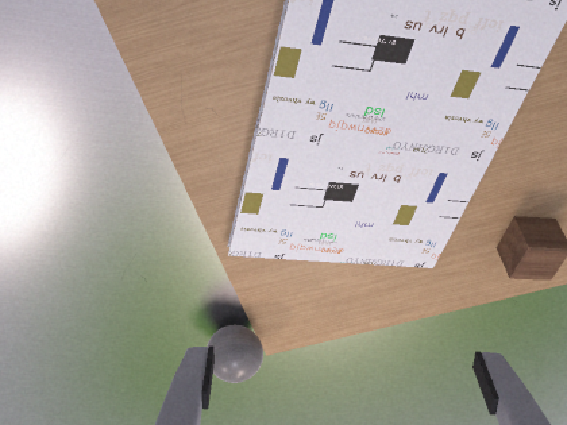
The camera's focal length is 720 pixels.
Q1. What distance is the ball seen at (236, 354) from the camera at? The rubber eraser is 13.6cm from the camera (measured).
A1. 58.7cm

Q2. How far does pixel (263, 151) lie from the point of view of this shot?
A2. 47.9cm

